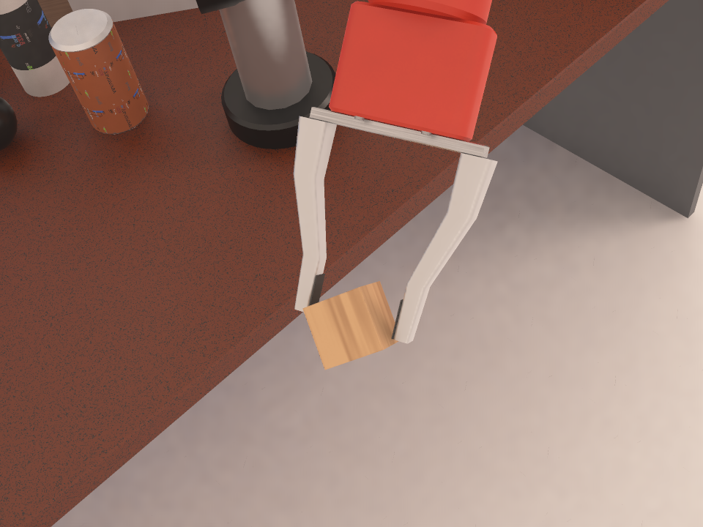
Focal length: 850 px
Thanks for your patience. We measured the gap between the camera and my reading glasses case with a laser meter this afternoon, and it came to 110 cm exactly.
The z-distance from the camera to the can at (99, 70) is 86.3 cm.
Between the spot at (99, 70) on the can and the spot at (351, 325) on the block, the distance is 56.4 cm.
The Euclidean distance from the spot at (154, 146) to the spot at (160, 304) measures 21 cm.
